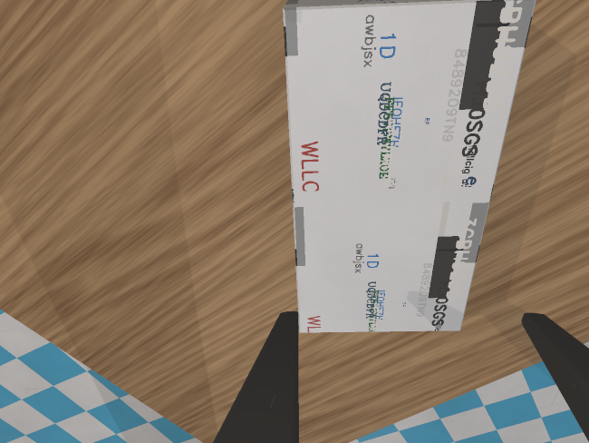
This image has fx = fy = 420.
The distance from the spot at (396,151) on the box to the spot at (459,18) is 5.1 cm.
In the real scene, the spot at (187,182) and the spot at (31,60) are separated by 9.2 cm, point to point.
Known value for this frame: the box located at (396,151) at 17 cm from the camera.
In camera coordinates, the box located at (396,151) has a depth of 17 cm.
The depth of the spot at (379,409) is 33.6 cm.
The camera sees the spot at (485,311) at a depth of 27.9 cm.
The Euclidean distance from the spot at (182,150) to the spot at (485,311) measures 22 cm.
